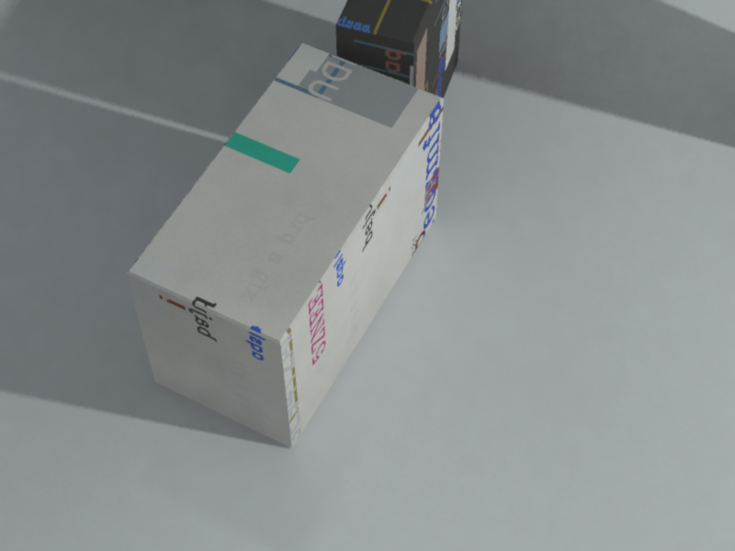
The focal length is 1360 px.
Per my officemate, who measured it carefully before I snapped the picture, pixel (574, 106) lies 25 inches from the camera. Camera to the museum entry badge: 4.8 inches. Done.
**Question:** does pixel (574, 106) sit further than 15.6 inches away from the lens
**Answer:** yes

